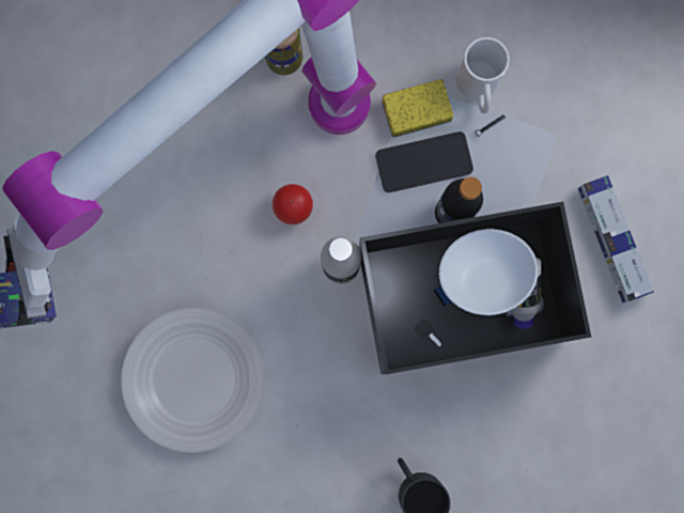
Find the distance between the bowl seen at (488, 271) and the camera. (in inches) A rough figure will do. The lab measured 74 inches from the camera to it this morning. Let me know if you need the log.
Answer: Based on your figure, 74 inches.
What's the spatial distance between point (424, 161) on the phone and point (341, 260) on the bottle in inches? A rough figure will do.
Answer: It comes to 16 inches.
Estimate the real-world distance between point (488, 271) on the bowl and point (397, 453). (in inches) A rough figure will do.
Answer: 17 inches
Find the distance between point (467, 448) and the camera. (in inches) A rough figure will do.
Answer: The camera is 79 inches from point (467, 448).
